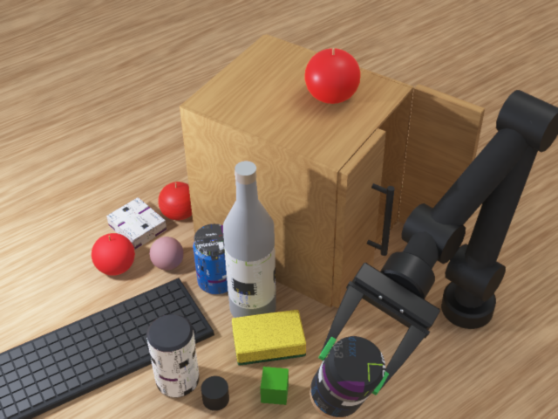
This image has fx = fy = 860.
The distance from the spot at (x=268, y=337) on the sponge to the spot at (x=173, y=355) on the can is 0.17 m.
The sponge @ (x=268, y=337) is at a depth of 1.32 m.
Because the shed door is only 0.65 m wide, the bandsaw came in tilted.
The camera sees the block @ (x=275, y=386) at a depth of 1.26 m.
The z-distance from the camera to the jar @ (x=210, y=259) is 1.36 m.
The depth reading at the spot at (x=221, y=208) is 1.41 m.
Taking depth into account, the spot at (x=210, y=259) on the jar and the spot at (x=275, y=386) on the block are 0.23 m apart.
